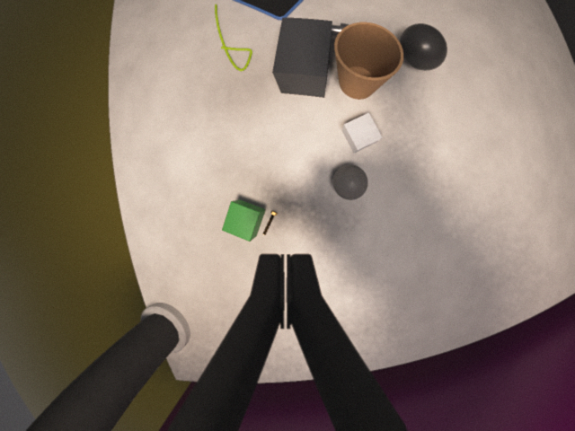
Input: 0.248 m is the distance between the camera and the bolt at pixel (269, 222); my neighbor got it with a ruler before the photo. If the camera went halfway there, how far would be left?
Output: 0.124 m
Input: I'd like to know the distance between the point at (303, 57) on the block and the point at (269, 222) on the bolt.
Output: 0.15 m
